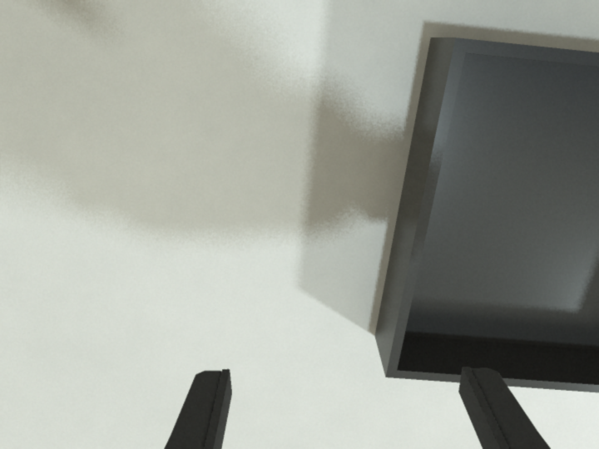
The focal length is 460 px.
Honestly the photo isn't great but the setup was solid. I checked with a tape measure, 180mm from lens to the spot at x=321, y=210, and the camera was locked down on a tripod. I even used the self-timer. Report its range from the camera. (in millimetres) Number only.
180
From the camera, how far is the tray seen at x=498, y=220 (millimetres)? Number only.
179
